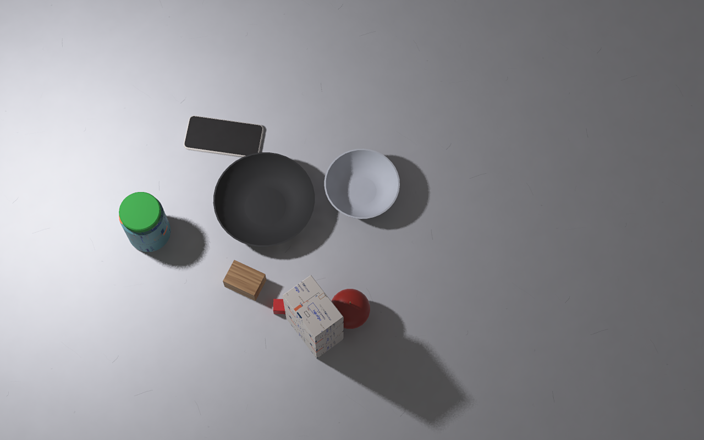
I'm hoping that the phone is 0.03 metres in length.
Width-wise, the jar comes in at 0.08 metres.
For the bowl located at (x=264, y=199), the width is 0.19 metres.
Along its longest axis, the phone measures 0.15 metres.
